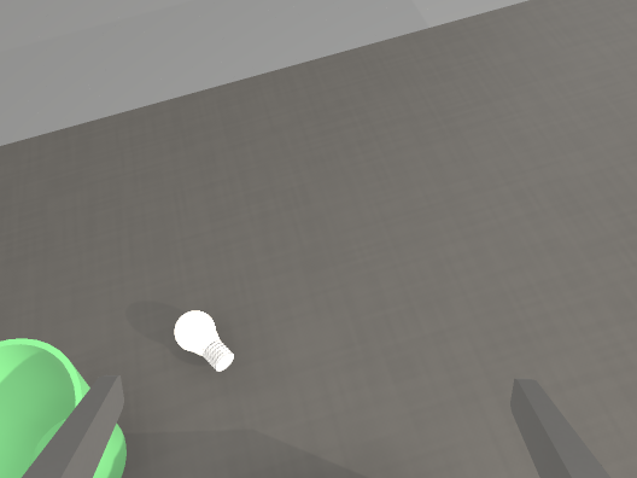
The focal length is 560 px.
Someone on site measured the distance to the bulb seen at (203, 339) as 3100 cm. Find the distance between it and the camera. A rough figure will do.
About 33 cm, going by the photo. Is 3100 cm a typo?
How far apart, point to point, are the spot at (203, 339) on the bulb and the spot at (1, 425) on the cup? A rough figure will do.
My estimate is 11 cm.
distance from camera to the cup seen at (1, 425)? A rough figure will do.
The depth is 30 cm.
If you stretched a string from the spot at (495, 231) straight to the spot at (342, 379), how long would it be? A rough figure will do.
It's about 14 cm.
